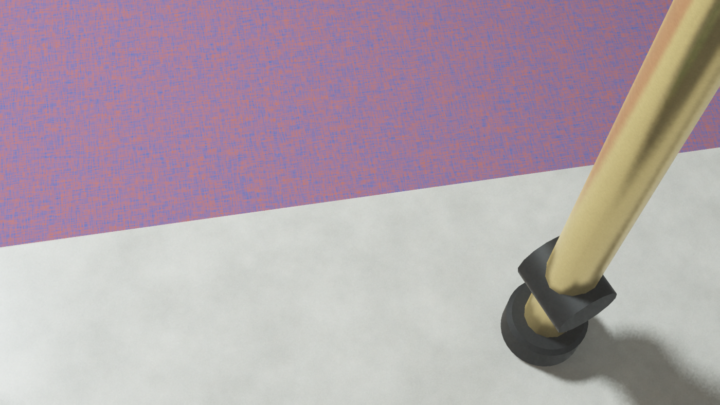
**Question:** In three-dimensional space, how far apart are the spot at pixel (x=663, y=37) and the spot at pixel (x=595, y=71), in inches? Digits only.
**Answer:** 52

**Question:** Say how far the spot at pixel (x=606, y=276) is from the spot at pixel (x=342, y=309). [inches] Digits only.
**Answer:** 9.3

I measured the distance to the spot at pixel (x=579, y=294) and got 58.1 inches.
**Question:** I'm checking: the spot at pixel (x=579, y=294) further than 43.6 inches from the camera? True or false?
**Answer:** true

